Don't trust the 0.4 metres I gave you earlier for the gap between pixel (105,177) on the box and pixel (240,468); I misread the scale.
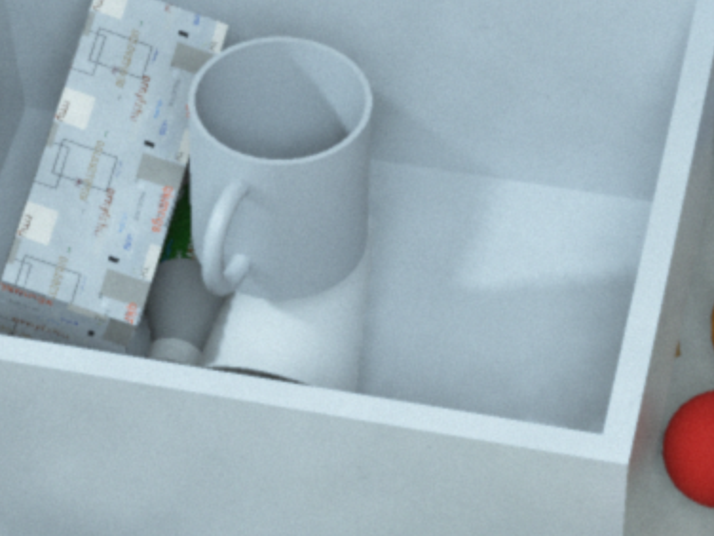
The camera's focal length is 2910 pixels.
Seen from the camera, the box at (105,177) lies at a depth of 1.5 metres.
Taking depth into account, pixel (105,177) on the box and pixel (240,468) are 0.2 metres apart.
